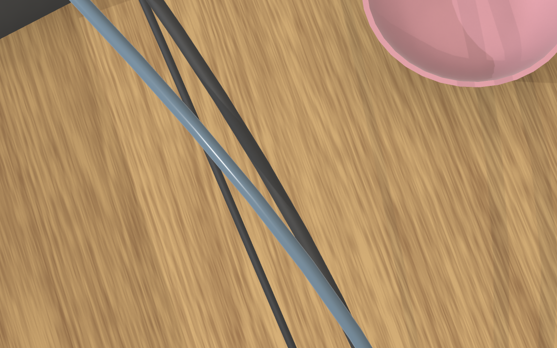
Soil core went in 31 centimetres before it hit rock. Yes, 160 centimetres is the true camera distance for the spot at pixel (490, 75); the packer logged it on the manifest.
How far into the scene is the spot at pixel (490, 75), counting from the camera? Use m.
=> 1.6 m
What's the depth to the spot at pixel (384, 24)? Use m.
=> around 1.61 m
